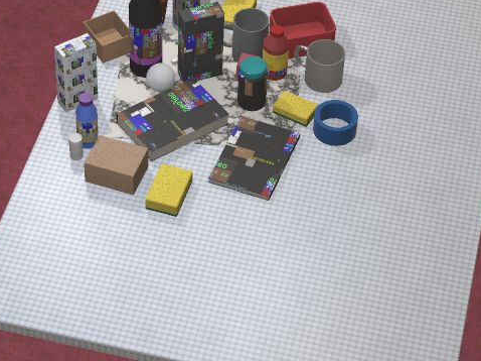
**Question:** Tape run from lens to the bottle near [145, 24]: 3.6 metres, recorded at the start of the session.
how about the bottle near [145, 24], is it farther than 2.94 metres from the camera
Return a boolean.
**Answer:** true

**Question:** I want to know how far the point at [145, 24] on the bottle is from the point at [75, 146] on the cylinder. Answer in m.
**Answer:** 0.32 metres

